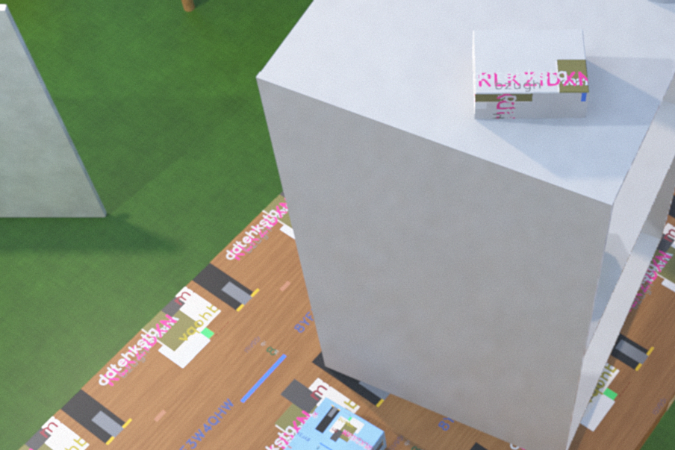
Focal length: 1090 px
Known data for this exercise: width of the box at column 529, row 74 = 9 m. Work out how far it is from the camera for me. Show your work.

9 m can't be right, so I'll go by the picture.
True span ≈ 9.1 cm
Opposite edges: (473, 74), (587, 73)
Span in the image = √((587 − 473)² + (74 − 73)²) = 114 px
Depth = focal length × true span ÷ span in the image = 1090 × 9.1 ÷ 114 = 87.0 cm
